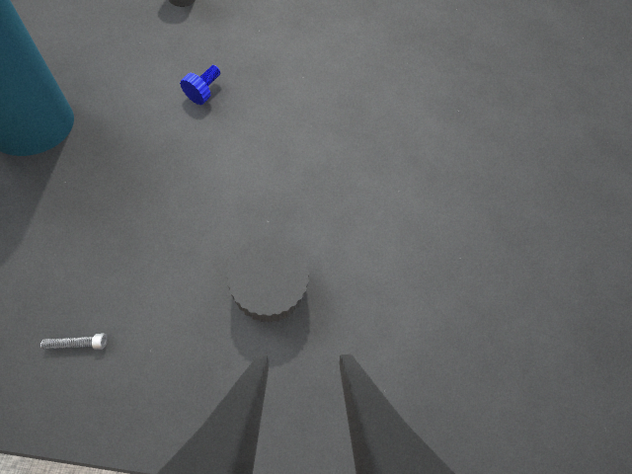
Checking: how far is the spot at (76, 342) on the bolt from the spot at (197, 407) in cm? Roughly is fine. roughly 8 cm
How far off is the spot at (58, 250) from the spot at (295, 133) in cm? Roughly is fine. roughly 20 cm
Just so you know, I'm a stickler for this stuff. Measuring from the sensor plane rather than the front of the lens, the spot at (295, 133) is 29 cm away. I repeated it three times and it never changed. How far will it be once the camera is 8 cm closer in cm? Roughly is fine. 21 cm
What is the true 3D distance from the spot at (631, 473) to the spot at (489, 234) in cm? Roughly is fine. roughly 18 cm
